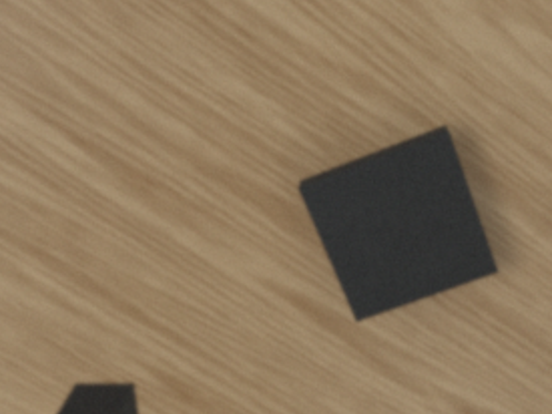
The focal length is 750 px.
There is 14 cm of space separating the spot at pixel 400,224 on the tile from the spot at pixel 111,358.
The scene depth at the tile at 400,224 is 28.7 cm.
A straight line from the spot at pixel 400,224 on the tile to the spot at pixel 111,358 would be 14 cm long.
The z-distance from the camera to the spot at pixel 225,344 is 32.4 cm.
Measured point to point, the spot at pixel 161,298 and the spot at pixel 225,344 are 3.4 cm apart.
